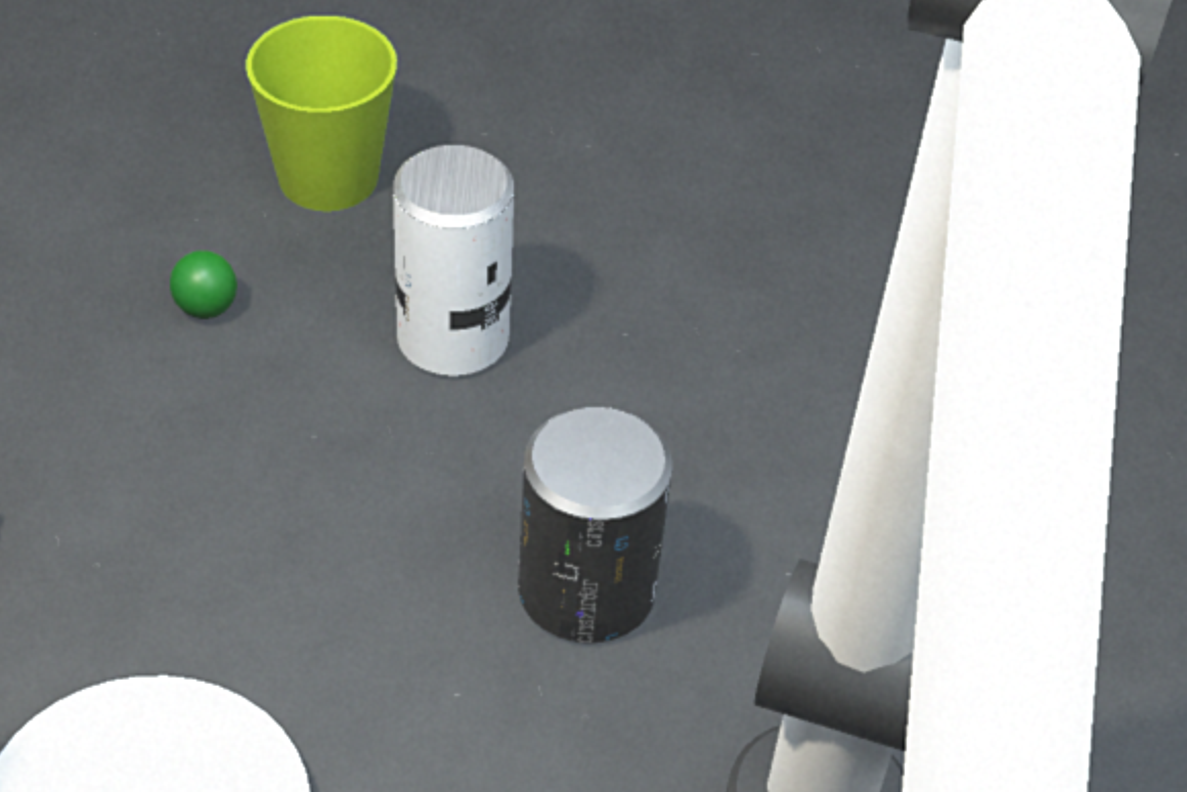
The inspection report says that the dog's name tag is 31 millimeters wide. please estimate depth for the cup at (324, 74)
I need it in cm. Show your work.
Physical size ≈ 7.5 cm
Endpoints: (260, 113), (387, 113)
Apparent size = 387 - 260 = 127 px
Focal length ≈ 2070 px
Distance = focal length · physical size / apparent size = 2070 · 7.5 / 127 = 122.2 cm
